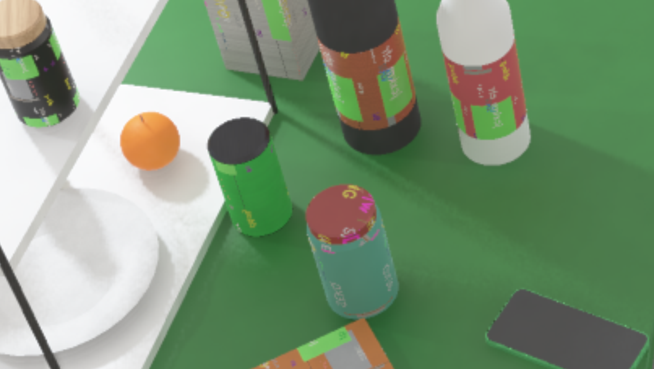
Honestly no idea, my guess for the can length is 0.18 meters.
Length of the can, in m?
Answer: 0.13 meters
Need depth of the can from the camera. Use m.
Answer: 1.97 meters
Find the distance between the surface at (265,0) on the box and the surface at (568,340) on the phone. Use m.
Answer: 0.53 meters
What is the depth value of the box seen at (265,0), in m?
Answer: 2.12 meters
